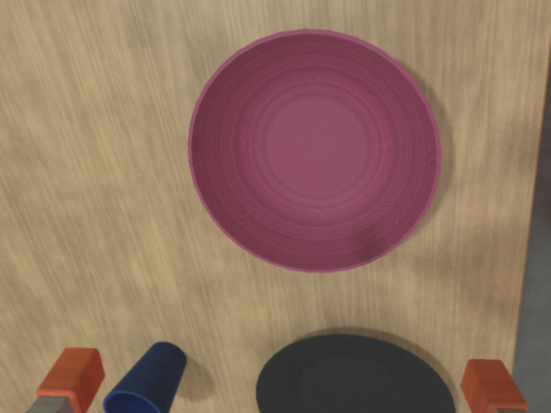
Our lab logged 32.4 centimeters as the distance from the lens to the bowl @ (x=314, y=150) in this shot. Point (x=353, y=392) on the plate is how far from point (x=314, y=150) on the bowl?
27.3 centimeters
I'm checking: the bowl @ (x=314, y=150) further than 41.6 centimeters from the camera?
No
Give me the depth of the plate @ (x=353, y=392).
42.9 centimeters
